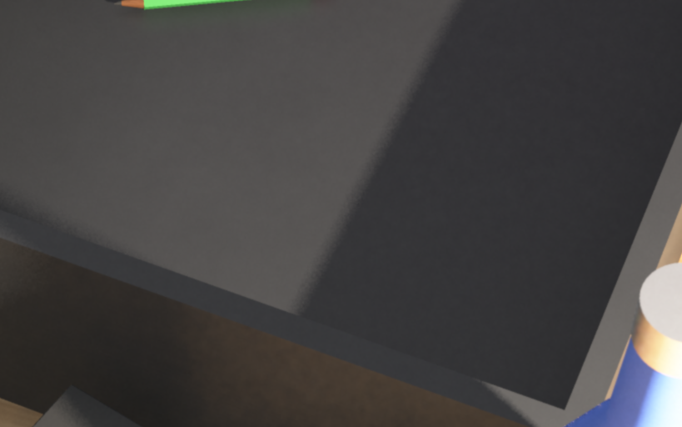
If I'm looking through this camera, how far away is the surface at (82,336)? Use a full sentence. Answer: Measured from the camera, the surface at (82,336) is 892 millimeters away.
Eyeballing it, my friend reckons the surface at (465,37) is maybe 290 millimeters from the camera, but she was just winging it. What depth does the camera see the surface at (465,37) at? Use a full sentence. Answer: The distance from the camera to the surface at (465,37) is 1105 millimeters.
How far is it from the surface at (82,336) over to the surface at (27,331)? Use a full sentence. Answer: As the crow flies, the surface at (82,336) to the surface at (27,331) is 28 millimeters.
